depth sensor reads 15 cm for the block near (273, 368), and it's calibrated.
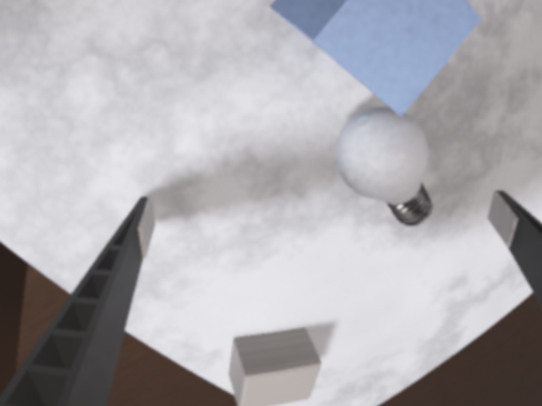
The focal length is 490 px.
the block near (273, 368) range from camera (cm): 15
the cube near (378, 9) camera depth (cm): 8.1
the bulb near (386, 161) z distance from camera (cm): 10.7
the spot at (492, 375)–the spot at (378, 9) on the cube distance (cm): 196.3
